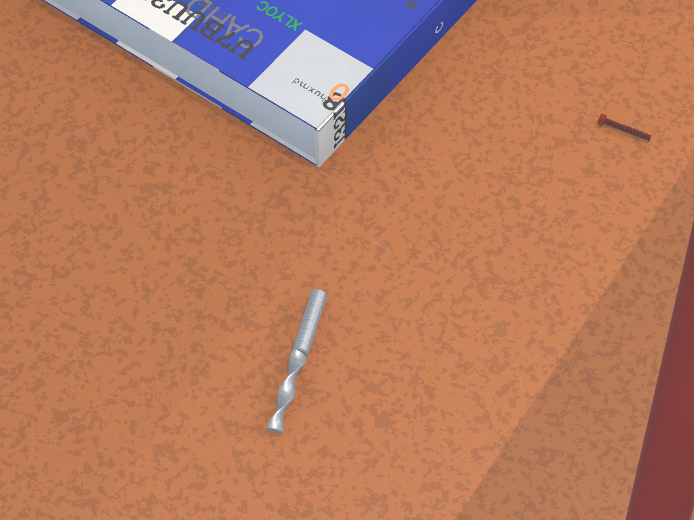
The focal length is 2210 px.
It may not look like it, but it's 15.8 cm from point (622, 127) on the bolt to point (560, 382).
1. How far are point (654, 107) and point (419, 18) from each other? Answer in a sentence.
I get 13.2 cm.
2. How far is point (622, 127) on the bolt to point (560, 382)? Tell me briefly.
15.8 cm
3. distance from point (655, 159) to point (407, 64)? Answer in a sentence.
I get 13.9 cm.
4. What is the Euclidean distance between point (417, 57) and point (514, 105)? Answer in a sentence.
I get 5.8 cm.
